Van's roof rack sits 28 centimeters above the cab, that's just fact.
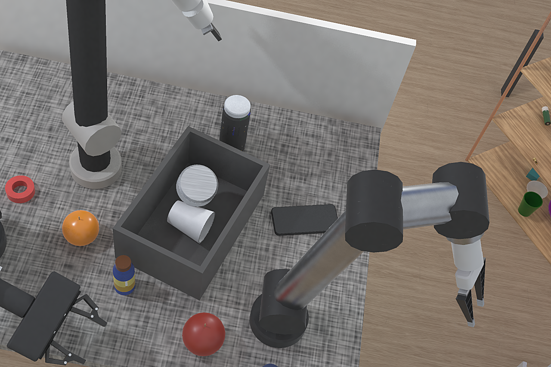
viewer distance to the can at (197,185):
158 centimeters
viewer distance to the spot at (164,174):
160 centimeters
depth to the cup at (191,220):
157 centimeters
